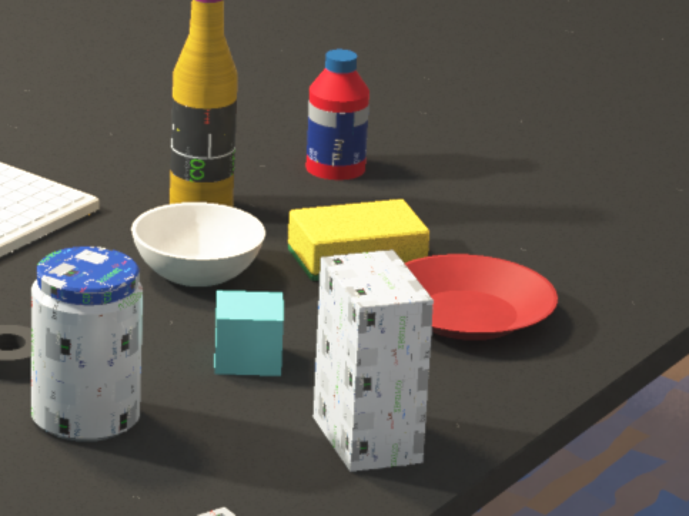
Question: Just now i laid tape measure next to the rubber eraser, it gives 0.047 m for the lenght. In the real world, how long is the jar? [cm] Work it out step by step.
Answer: Depth ≈ 261.3 cm
Edges: (87, 247), (87, 441)
Span in pixels = 441 − 247 = 194 px
Focal length ≈ 3210 px
True span = depth × span in pixels / focal length = 261.3 × 194 / 3210 = 15.8 cm
